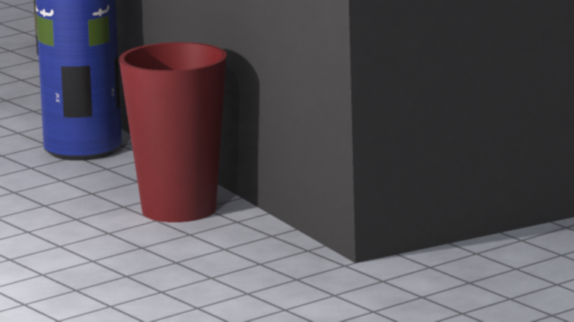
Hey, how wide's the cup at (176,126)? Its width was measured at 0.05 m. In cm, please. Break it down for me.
Physical span = 5.0 cm (your figure)
There's nothing to calculate: the width is 5.0 cm.
